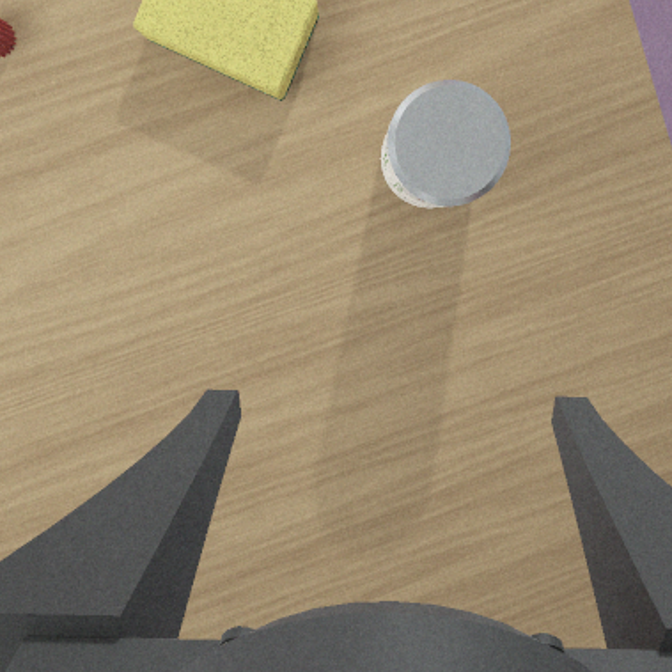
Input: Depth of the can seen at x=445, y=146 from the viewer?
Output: 36 centimeters.
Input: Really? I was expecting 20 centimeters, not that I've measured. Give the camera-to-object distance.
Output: 36 centimeters.
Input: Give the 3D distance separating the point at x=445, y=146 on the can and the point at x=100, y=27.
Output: 28 centimeters.
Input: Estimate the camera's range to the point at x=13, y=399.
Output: 52 centimeters.
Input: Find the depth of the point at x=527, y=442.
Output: 51 centimeters.
